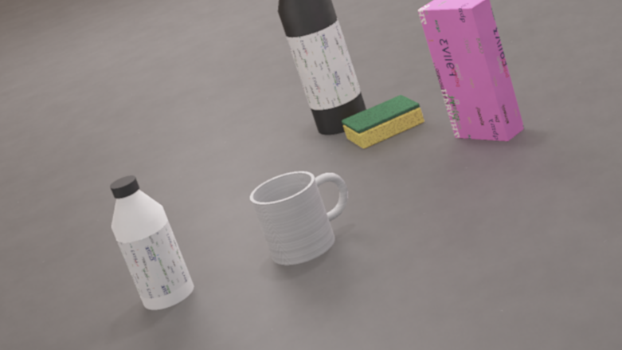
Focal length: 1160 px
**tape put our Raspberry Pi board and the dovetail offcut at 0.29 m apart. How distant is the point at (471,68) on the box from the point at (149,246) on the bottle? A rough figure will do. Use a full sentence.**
Measured in 3D, the distance from the point at (149,246) on the bottle to the point at (471,68) on the box is 0.4 m.

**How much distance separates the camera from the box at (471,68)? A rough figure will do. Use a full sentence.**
Measured from the camera, the box at (471,68) is 1.4 m away.

